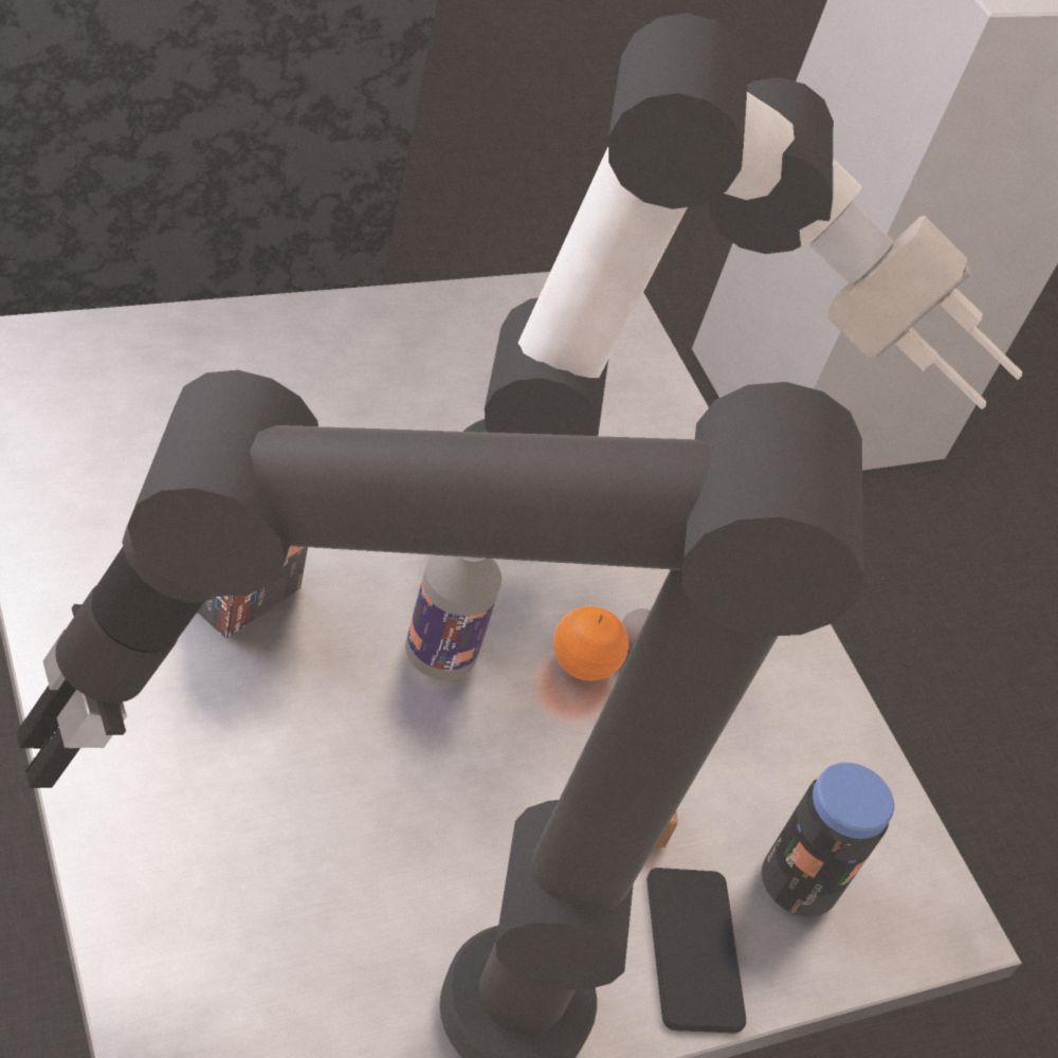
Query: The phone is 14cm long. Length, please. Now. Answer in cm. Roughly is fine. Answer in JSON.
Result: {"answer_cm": 14}
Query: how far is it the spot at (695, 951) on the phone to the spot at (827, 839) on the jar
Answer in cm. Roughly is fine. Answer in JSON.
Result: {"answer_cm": 15}
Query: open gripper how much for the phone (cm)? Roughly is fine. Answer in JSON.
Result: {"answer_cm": 7}
